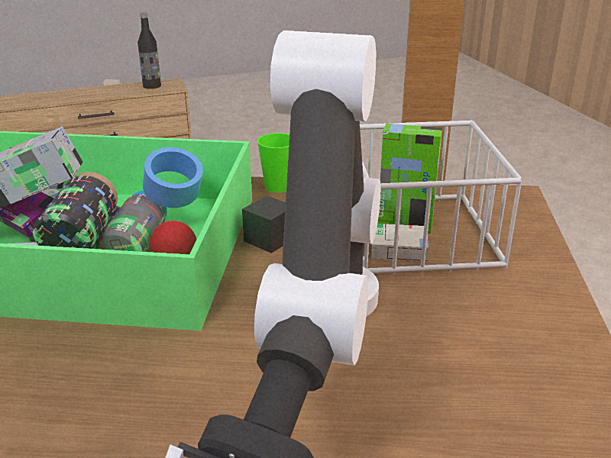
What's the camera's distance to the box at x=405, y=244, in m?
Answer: 1.113 meters
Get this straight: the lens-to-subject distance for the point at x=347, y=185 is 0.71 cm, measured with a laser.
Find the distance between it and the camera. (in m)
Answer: That 0.71 cm doesn't fit this picture. I'd estimate 0.707 meters.
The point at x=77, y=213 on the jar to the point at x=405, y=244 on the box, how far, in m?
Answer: 0.506 meters
